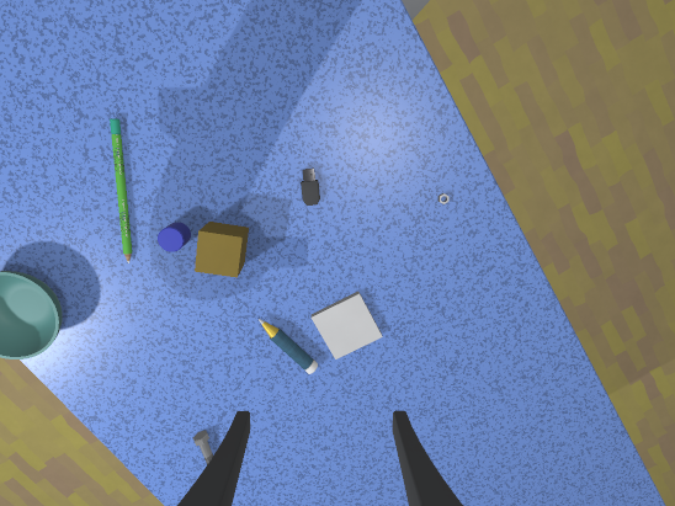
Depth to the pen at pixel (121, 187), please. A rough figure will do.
38 cm
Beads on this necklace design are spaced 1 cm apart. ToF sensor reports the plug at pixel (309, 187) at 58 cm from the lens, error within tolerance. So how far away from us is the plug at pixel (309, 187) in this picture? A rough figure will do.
58 cm
